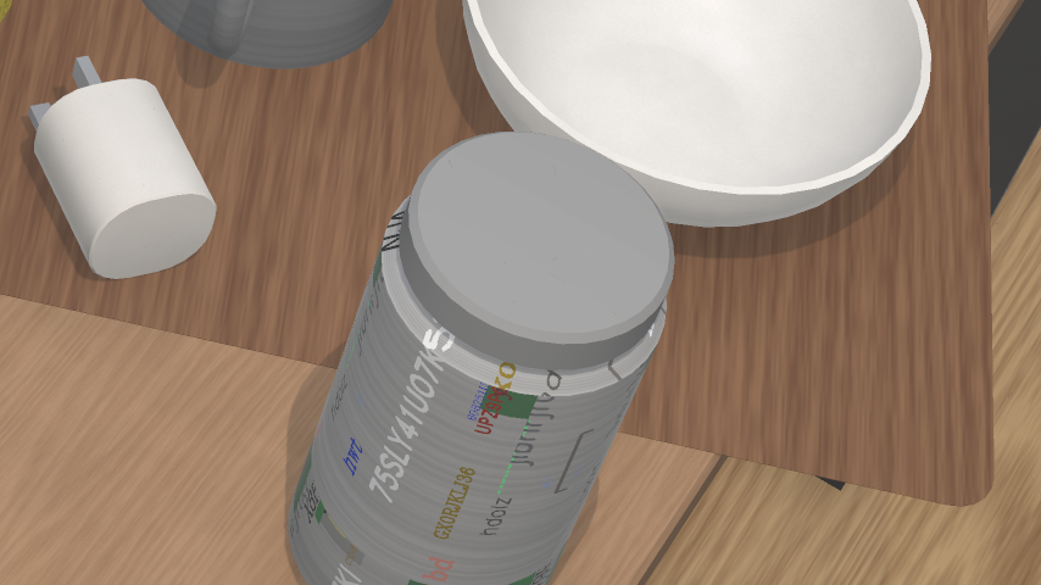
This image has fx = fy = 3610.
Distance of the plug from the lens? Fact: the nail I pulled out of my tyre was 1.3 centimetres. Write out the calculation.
Real size ≈ 4.1 cm
Edge pixels: (56, 196), (179, 134)
Apparent size = sqrt((179 - 56)^2 + (196 - 134)^2) = 138 px
Depth = focal length * real size / apparent size = 3610 * 4.1 / 138 = 107.3 cm
